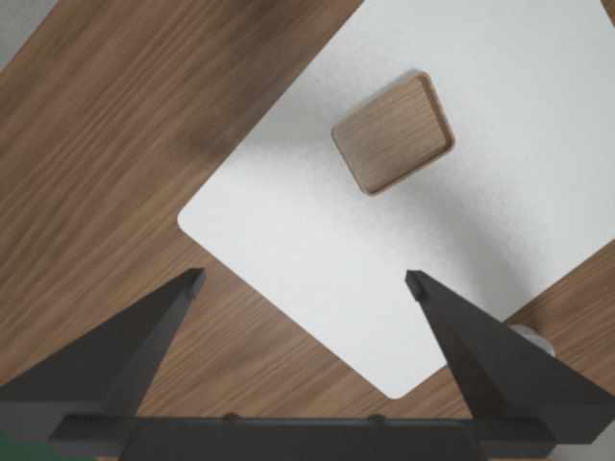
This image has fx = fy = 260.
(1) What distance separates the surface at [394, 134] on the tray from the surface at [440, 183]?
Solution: 6.9cm.
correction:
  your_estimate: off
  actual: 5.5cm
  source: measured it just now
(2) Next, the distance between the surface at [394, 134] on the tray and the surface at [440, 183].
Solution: 5.5cm.
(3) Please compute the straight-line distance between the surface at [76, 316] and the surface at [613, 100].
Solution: 46.3cm.
